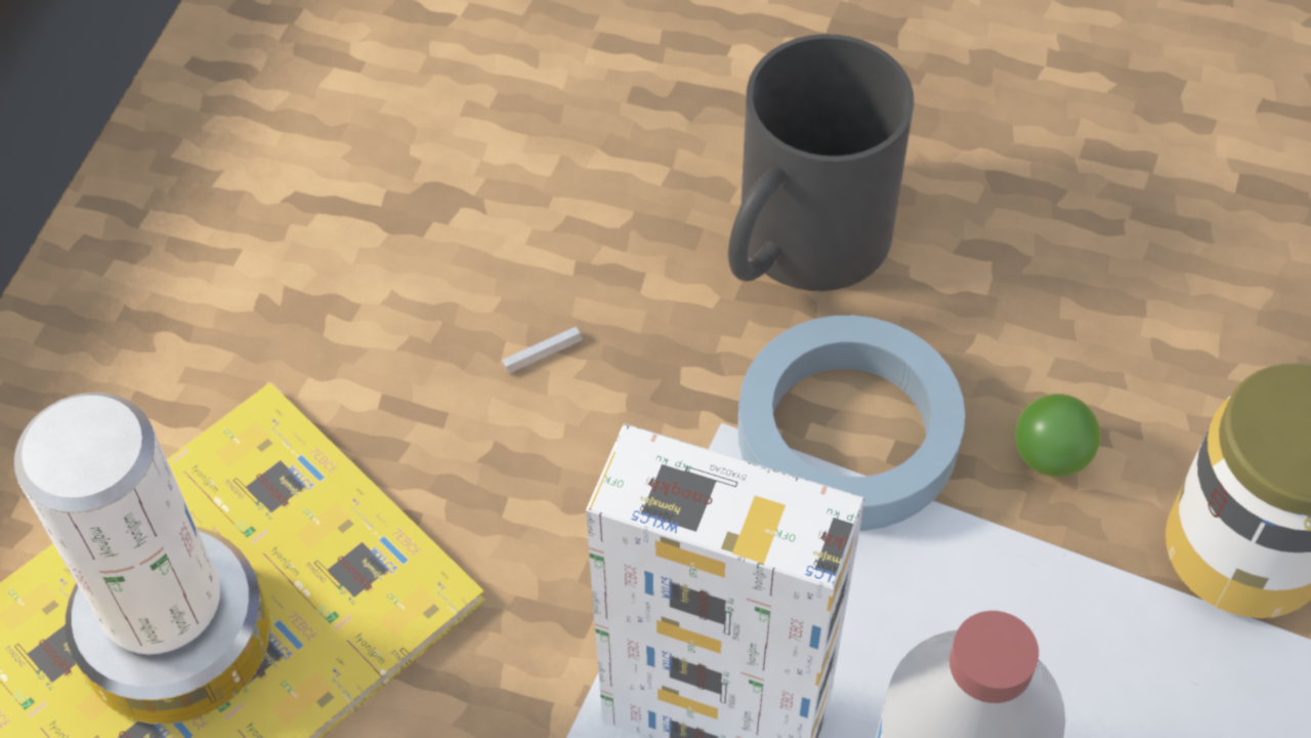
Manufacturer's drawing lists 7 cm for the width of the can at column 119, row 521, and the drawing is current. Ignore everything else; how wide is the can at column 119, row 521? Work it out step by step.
Real span ≈ 7.0 cm, as given
No estimate is needed, so the answer is 7.0 cm.
